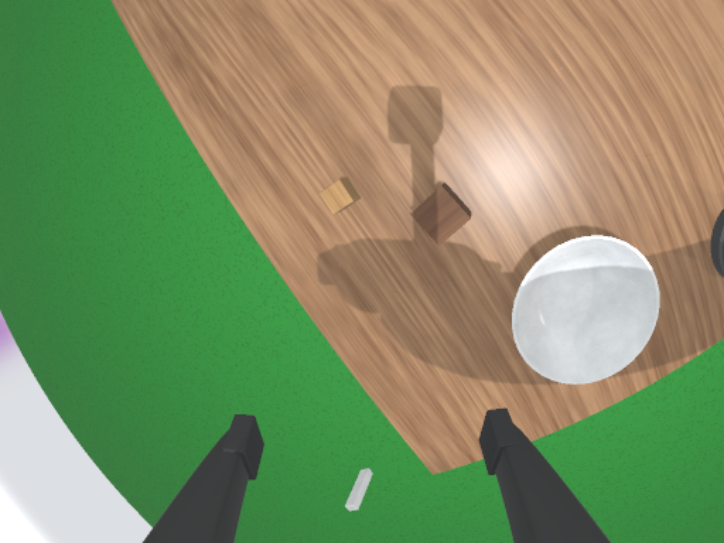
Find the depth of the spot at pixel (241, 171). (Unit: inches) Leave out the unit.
15.5

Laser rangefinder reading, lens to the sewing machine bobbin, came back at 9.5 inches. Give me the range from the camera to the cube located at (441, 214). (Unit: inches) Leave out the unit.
12

